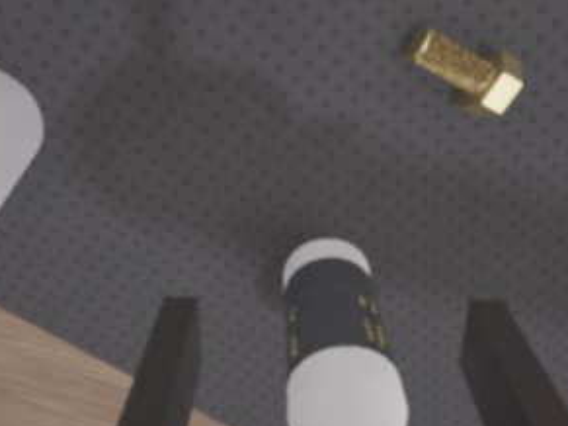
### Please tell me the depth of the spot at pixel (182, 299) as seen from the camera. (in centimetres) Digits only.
12.1

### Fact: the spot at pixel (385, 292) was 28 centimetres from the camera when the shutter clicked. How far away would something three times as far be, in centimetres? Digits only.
84

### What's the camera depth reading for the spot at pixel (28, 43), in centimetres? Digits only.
20.4

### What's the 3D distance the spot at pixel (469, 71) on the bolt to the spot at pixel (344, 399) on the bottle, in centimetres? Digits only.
13.4

